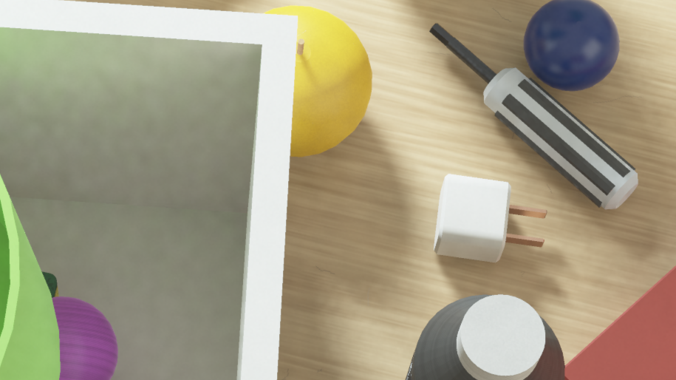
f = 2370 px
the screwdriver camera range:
98cm
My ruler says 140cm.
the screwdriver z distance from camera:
140cm
